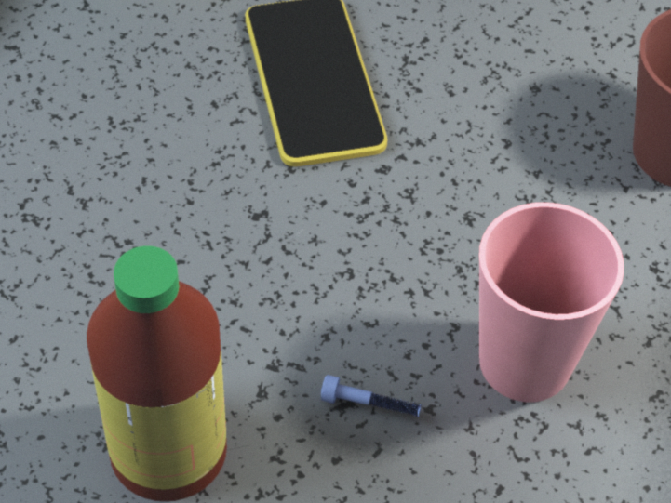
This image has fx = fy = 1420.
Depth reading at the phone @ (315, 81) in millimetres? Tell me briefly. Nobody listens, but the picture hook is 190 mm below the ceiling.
The distance between the lens and the phone @ (315, 81) is 964 mm.
